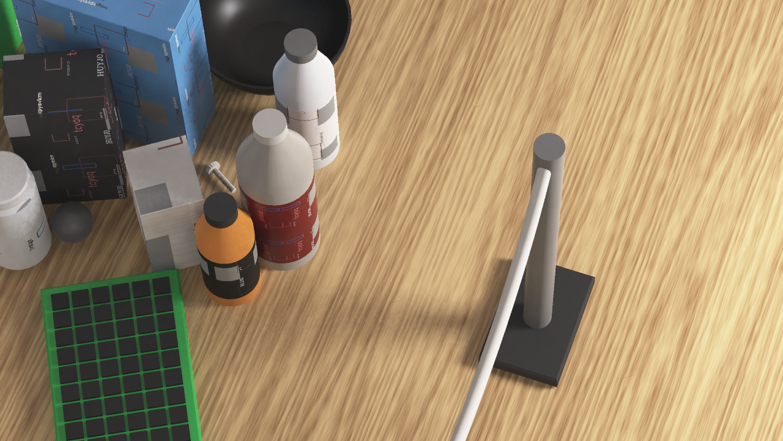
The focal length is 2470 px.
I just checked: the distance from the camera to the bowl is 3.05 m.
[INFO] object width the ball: 0.05 m.
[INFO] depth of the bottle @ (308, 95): 2.82 m.
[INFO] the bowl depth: 3.05 m.
